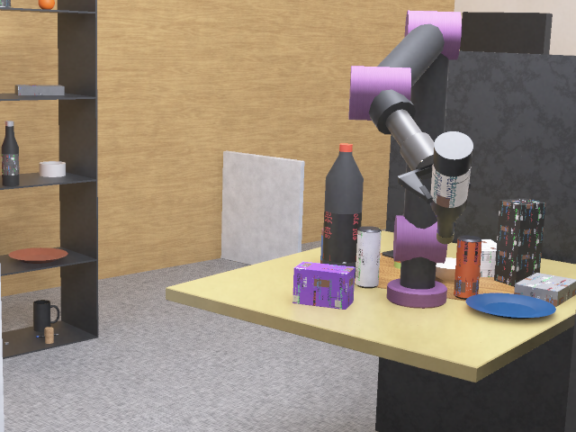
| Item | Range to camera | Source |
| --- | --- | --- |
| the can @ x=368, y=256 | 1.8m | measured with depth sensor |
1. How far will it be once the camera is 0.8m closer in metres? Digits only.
1
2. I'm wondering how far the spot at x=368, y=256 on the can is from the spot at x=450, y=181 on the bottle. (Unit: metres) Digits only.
0.6
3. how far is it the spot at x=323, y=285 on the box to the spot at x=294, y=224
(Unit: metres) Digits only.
2.4
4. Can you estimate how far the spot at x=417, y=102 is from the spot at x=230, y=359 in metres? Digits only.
1.6
